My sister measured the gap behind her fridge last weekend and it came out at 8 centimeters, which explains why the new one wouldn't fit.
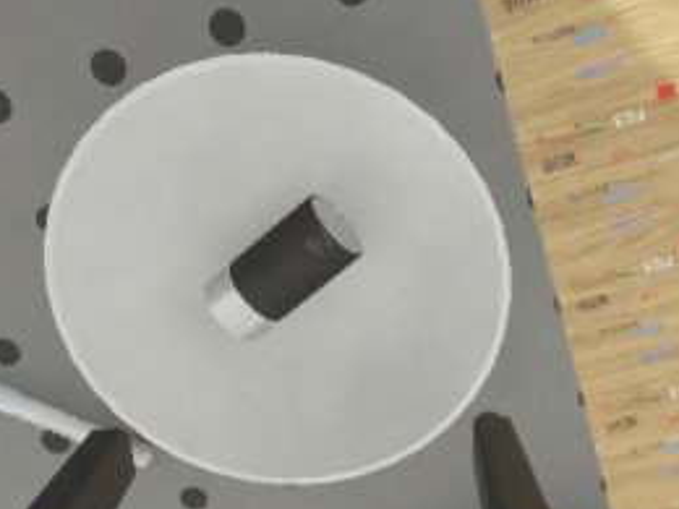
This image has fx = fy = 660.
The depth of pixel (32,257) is 32 centimeters.
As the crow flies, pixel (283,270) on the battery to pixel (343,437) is 8 centimeters.
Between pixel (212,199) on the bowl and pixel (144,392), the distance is 8.6 centimeters.
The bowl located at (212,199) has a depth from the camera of 29.5 centimeters.
